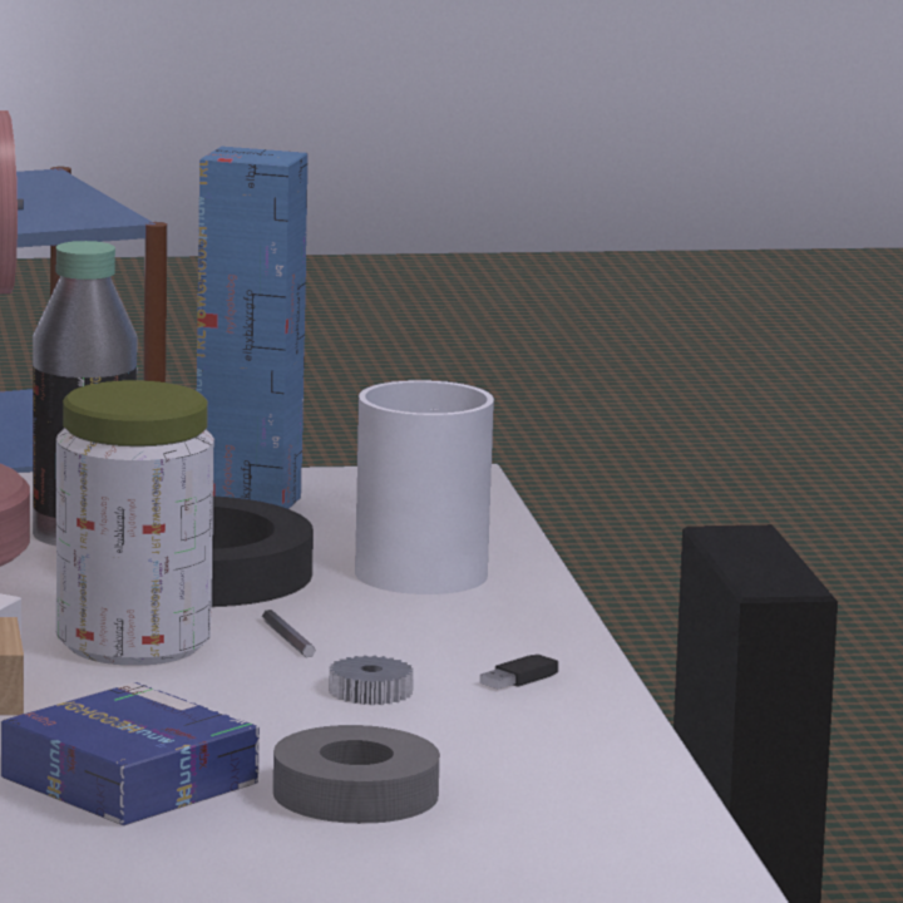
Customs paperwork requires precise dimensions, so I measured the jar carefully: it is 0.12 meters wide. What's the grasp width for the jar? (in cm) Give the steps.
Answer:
Actual span = 12.0 cm (your figure)
There's nothing to calculate: the width is 12.0 cm.
